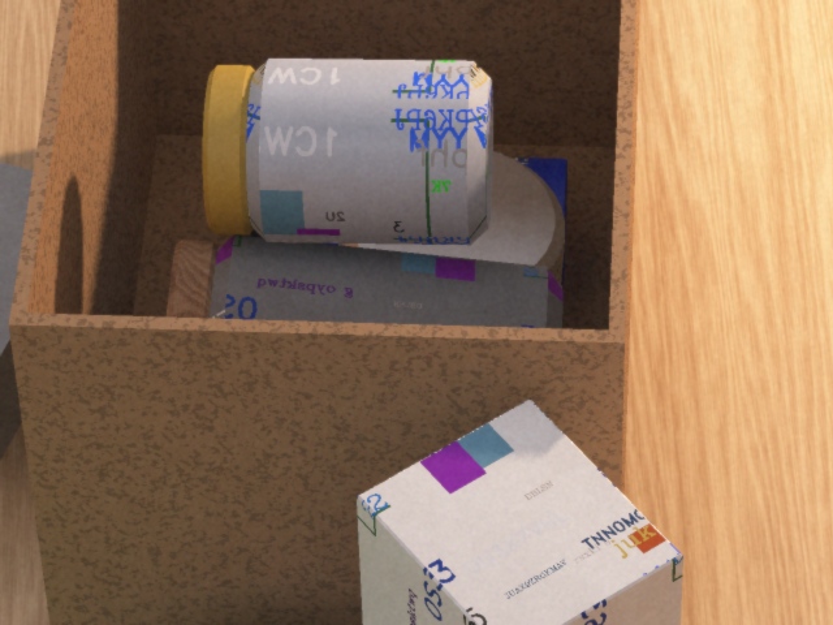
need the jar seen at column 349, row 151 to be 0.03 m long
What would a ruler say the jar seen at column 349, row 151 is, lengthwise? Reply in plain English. The overall length of the jar seen at column 349, row 151 works out to 0.1 m.
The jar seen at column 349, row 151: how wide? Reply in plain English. For the jar seen at column 349, row 151, the width is 0.06 m.
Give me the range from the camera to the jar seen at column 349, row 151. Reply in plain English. The jar seen at column 349, row 151 sits 1.49 m from the camera.
